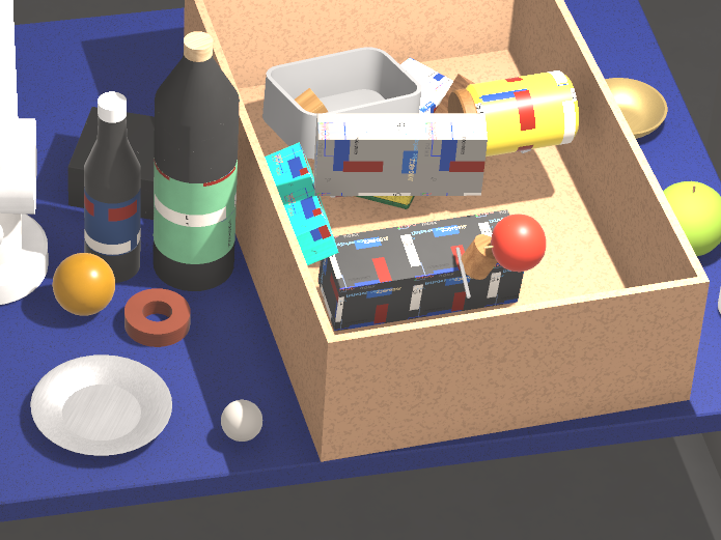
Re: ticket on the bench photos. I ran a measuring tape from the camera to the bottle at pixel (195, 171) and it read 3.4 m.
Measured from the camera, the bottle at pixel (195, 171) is 3.4 m away.
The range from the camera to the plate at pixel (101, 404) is 3.38 m.
